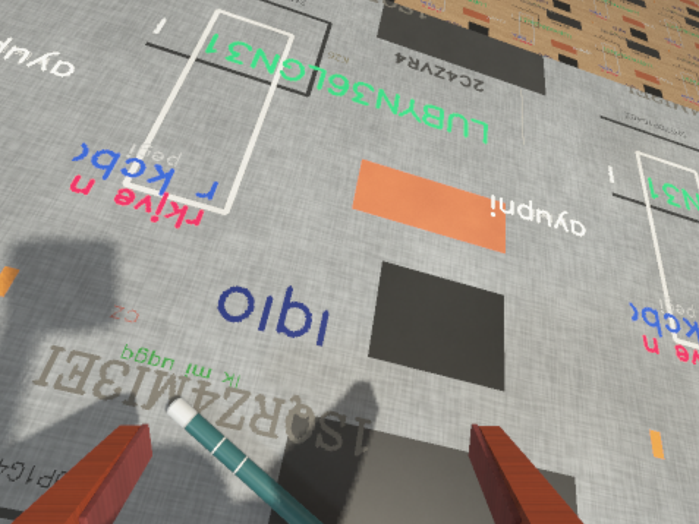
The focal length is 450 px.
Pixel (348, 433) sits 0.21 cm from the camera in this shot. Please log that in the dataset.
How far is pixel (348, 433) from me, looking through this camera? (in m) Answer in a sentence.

It looks closer to 0.208 meters, so I'd double-check that 0.21 cm.

